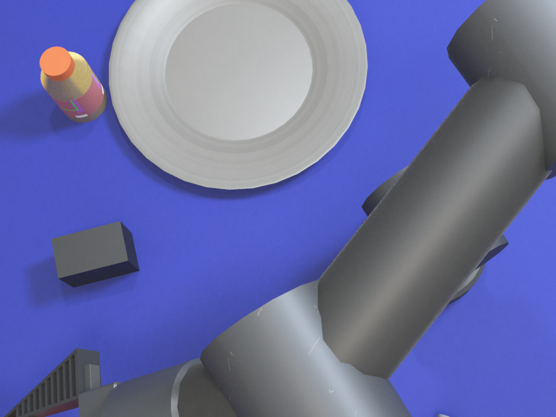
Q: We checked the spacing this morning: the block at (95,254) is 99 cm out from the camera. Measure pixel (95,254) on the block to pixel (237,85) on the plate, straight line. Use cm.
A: roughly 27.4 cm
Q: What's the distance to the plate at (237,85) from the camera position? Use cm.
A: roughly 109 cm
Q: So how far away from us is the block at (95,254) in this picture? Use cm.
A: 99 cm
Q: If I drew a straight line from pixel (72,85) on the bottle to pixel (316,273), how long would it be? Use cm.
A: roughly 35.3 cm
